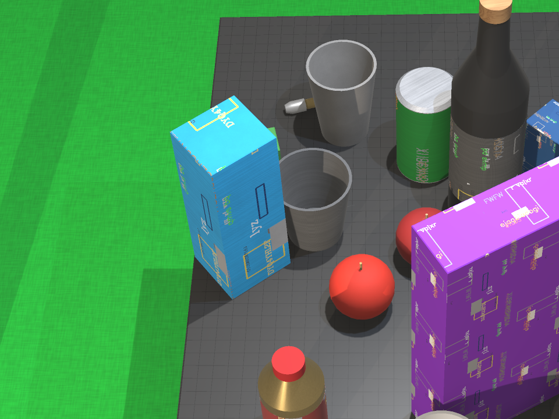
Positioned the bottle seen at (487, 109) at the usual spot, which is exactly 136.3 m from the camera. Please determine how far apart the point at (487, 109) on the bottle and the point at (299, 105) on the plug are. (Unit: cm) 31.6 cm
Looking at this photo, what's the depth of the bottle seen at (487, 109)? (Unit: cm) Roughly 136.3 cm. The 136.3 m figure must have the wrong number or unit.
